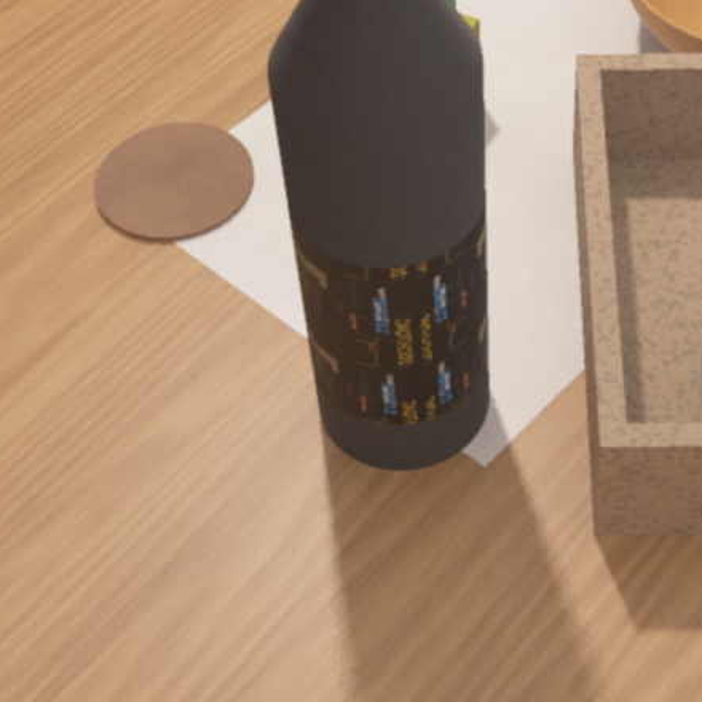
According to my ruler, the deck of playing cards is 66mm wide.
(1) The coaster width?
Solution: 91mm.
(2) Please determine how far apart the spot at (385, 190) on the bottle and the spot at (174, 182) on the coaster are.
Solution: 312mm.
